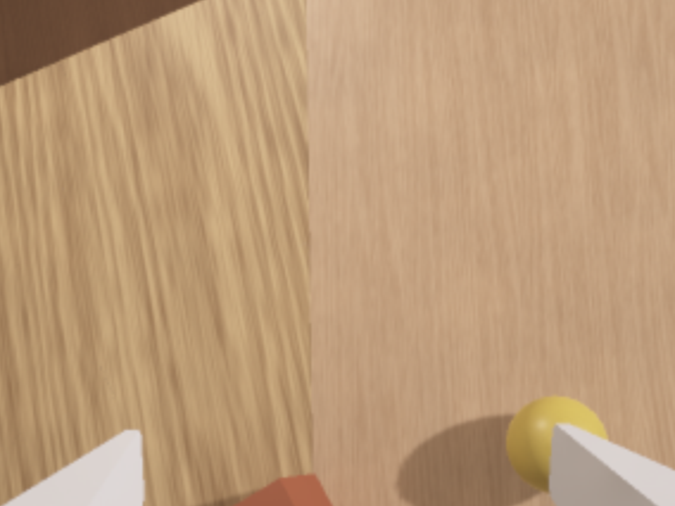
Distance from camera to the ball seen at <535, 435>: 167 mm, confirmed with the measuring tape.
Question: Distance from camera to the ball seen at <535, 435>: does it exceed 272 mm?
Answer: nope

